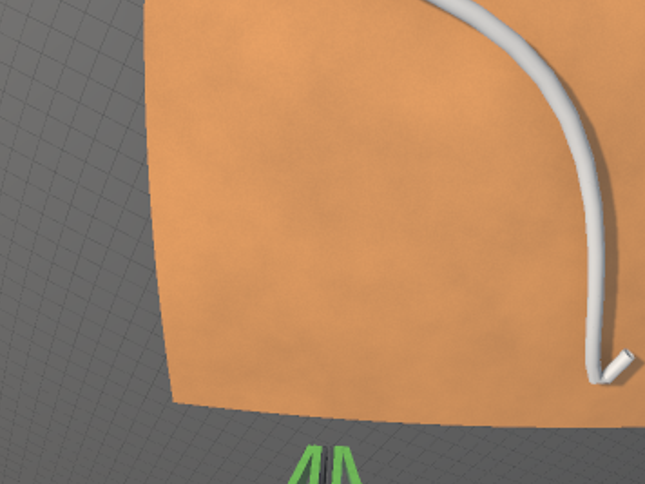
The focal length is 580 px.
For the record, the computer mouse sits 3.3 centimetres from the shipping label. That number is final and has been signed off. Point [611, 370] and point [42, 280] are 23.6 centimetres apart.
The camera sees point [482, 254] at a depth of 19.9 centimetres.
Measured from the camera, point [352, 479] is 11.3 centimetres away.
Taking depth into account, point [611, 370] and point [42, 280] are 23.6 centimetres apart.
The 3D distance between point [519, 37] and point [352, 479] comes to 12.6 centimetres.
